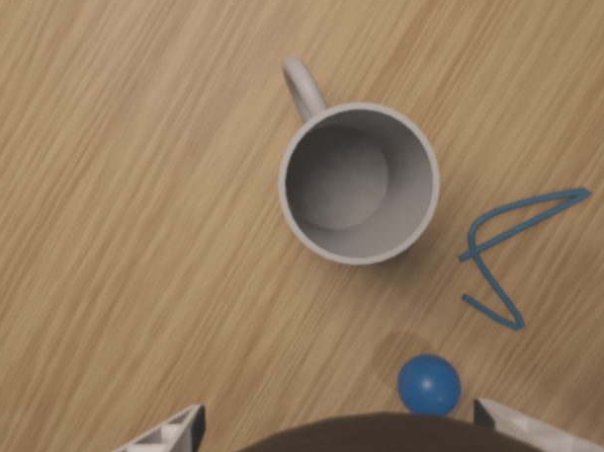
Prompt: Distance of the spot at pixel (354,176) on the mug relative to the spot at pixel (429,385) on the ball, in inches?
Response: About 5.7 inches

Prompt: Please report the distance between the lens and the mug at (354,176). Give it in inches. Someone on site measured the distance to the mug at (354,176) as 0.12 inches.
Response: It looks closer to 14 inches, so I'd double-check that 0.12 inches.

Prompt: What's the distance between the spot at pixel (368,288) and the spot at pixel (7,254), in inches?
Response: About 9.7 inches

